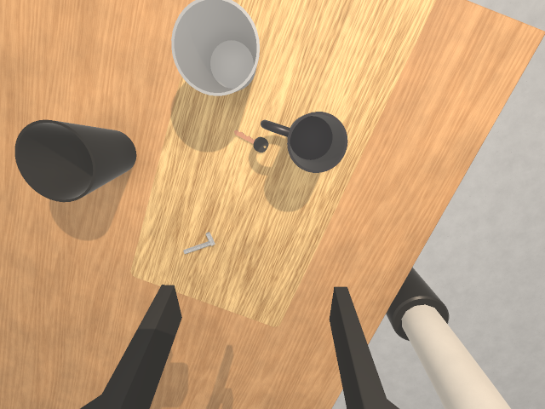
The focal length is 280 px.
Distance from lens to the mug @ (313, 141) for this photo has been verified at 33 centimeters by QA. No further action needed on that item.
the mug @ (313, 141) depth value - 33 centimeters
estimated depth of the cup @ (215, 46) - 30.5 centimeters
